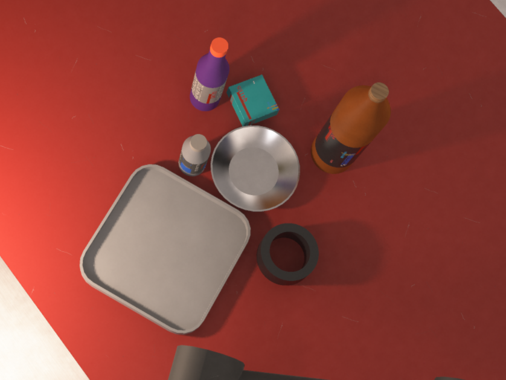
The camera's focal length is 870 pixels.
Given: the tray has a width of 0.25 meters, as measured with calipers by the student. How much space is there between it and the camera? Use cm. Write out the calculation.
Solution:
True size ≈ 25.0 cm (from the question)
Opposite edges: (106, 214), (224, 282)
Size in pixels = √((224 - 106)² + (282 - 214)²) = 136 px
Distance = focal length · true size / size in pixels = 870 · 25.0 / 136 = 159.9 cm
